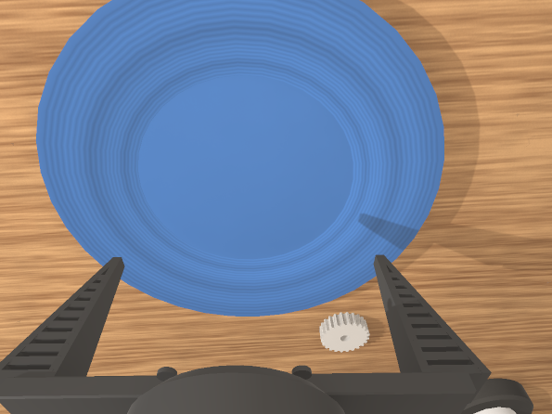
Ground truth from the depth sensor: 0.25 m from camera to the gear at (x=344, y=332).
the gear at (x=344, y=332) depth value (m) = 0.25
